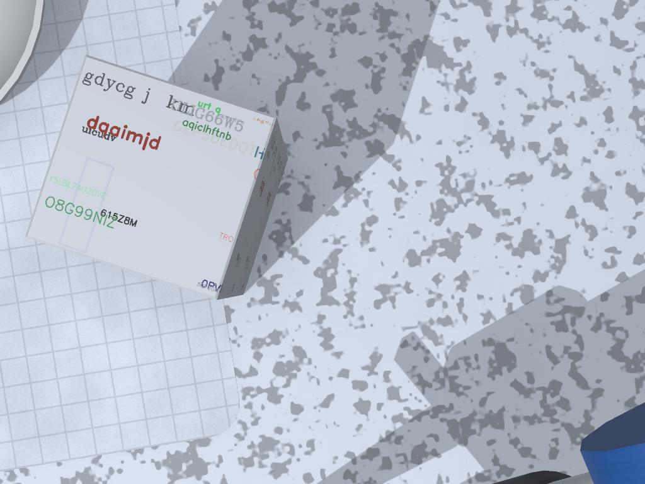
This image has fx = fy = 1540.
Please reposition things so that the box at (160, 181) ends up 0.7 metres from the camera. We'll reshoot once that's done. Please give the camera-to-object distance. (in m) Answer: 0.527
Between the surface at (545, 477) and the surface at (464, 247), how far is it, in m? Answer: 0.262
